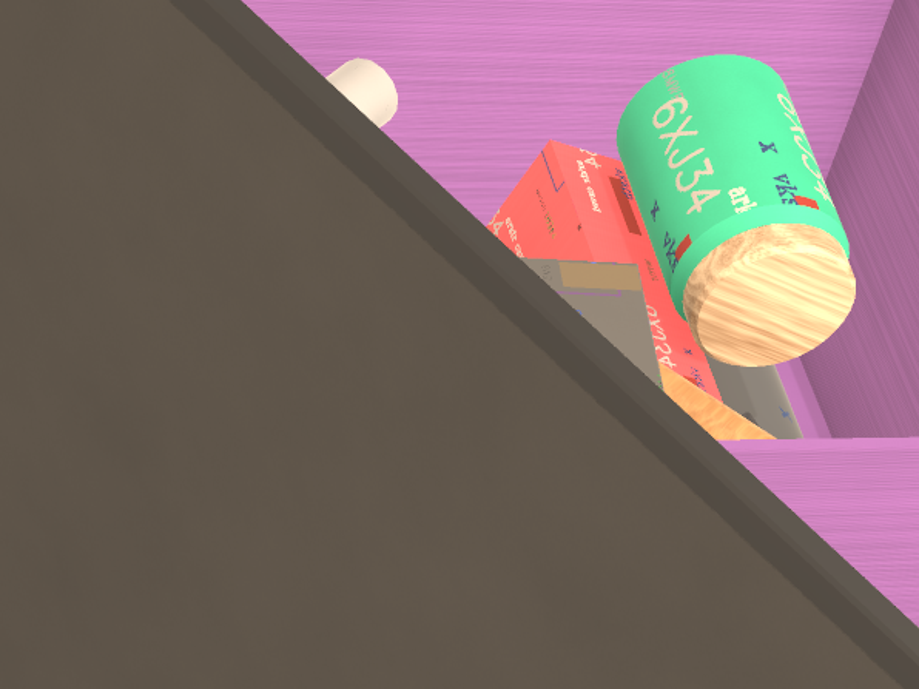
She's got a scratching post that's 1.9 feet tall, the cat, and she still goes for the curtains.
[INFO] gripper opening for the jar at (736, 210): 0.2 feet.
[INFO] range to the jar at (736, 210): 4.7 feet.
